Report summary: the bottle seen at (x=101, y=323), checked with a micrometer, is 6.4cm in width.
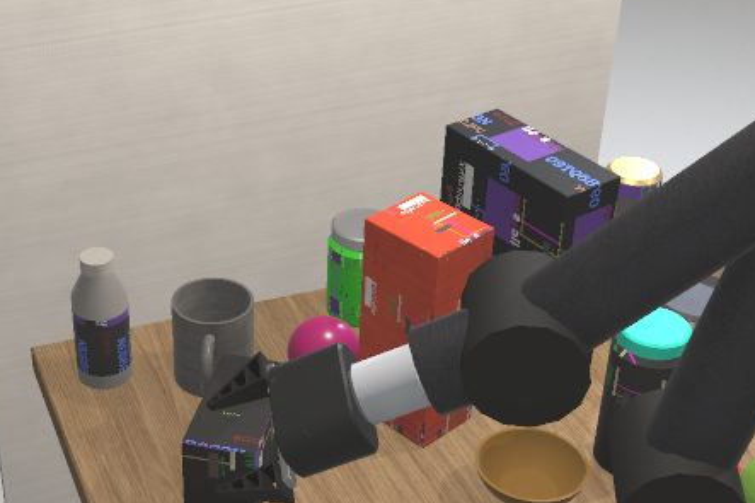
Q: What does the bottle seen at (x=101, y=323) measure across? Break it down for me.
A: True size ≈ 6.4 cm (your figure)
Answer: 6.4 cm
